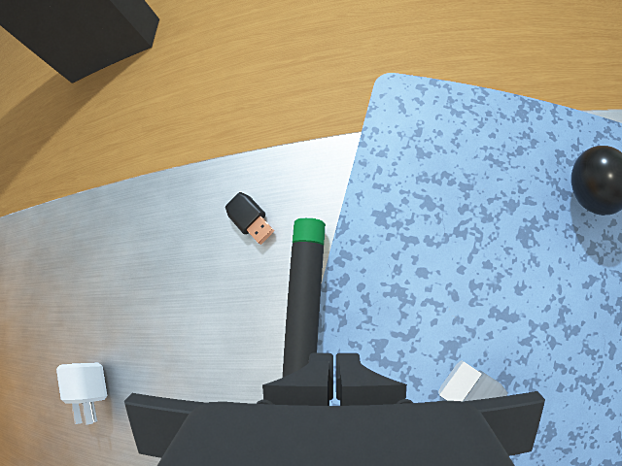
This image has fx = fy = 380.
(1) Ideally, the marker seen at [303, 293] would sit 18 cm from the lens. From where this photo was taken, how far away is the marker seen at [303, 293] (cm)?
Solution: 19.5
